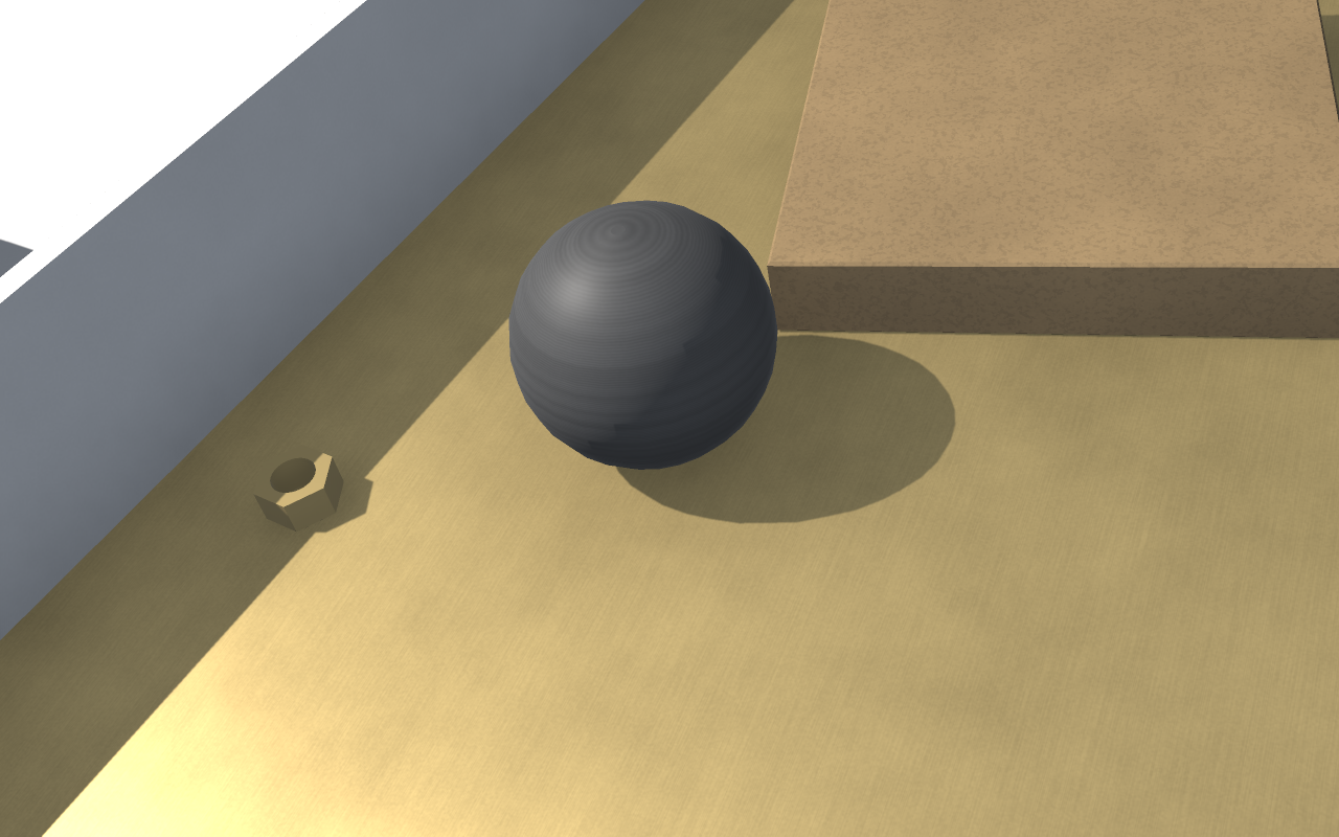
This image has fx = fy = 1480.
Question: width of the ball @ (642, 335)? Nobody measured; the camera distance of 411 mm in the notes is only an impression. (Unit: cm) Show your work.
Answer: Depth ≈ 35.3 cm
Edge pixels: (509, 335), (776, 335)
Size in pixels = 776 - 509 = 267 px
Real size = depth · size in pixels / focal length = 35.3 · 267 / 1480 = 6.4 cm
